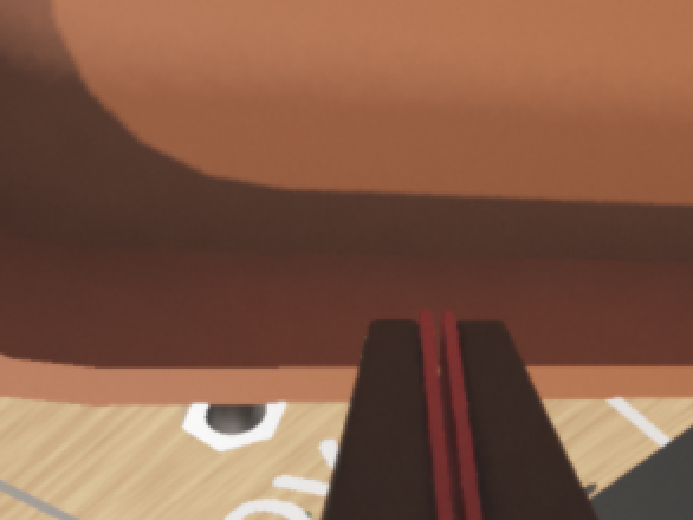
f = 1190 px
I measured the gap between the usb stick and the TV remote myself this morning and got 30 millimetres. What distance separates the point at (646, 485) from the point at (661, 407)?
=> about 24 millimetres
